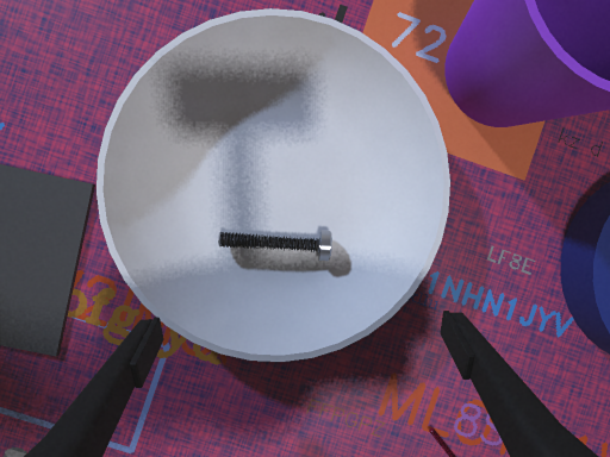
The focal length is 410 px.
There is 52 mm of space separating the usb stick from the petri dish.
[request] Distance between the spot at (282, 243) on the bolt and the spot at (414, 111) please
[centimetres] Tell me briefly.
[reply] It comes to 8.8 centimeters.
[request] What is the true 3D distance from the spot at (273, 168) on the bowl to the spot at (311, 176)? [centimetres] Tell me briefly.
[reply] That's roughly 2 centimeters.
